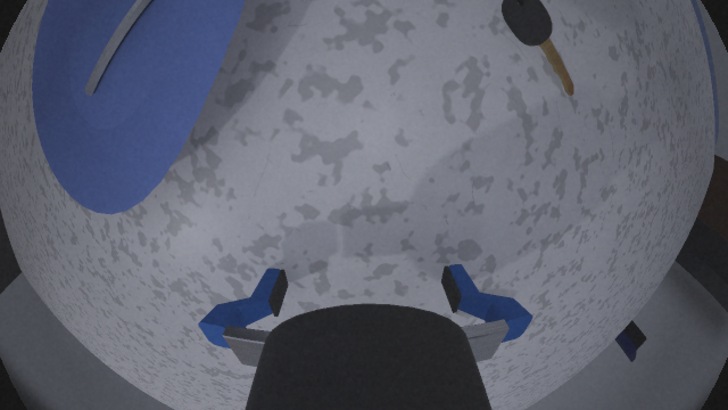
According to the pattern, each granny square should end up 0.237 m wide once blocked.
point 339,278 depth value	0.122 m.
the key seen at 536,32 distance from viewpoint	0.071 m.
